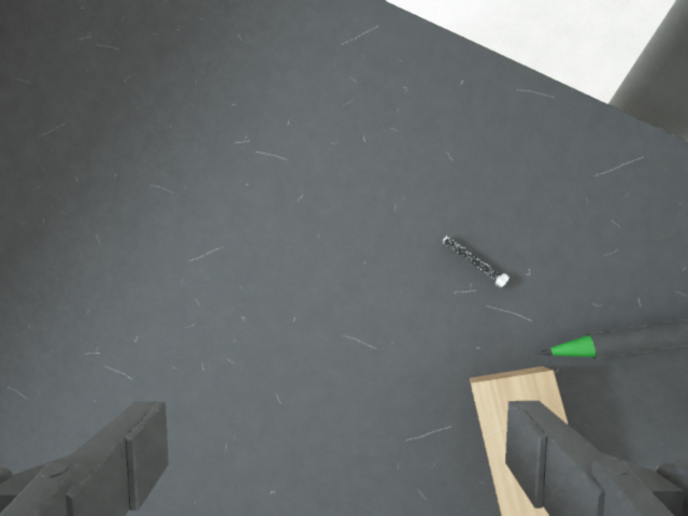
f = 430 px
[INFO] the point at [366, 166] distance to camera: 298 millimeters
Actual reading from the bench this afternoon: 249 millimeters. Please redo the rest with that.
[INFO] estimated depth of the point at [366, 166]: 249 millimeters
